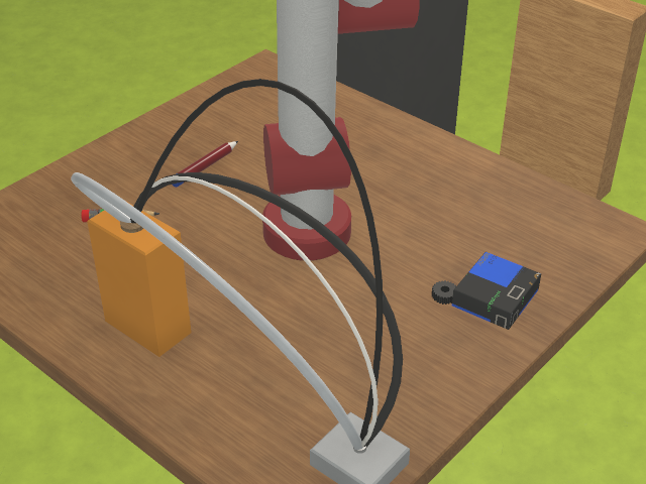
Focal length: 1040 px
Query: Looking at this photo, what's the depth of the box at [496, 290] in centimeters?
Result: 122.2 cm
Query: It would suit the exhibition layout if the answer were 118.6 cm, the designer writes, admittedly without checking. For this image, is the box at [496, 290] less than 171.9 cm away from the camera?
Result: Yes
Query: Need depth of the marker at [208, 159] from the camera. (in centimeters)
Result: 145 cm
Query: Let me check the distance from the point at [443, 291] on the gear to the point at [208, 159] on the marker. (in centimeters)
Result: 40.2 cm
